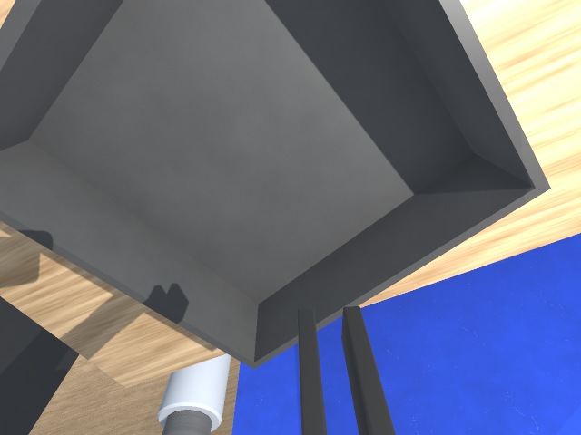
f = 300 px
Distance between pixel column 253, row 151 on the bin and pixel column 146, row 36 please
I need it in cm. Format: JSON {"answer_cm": 11}
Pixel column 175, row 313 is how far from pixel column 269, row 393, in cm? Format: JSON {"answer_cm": 49}
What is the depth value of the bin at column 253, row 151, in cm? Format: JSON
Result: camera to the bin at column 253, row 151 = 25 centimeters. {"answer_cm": 25}
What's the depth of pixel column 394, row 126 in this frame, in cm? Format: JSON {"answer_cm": 24}
